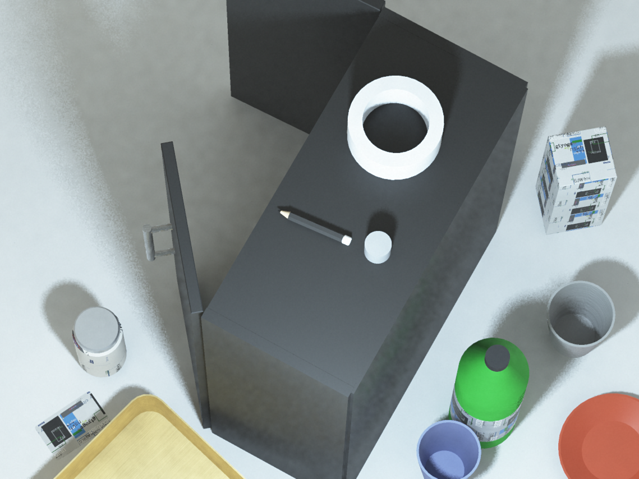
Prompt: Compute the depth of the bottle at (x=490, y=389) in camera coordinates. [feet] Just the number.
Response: 12.8

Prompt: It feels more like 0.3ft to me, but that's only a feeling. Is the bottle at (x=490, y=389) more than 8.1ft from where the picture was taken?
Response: yes

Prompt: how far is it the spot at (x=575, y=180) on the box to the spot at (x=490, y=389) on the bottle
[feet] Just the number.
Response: 1

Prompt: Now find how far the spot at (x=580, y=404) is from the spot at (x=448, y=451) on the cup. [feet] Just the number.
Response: 0.6

